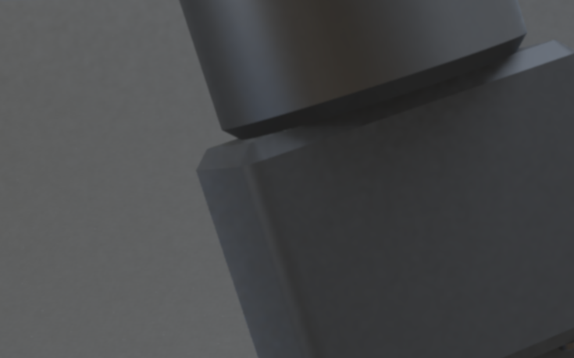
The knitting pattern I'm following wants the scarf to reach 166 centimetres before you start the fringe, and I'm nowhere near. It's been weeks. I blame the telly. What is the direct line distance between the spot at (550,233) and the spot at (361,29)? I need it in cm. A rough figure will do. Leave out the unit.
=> 6
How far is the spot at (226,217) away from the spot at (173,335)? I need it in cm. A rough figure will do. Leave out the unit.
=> 219
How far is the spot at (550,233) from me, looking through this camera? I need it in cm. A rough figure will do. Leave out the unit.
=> 24
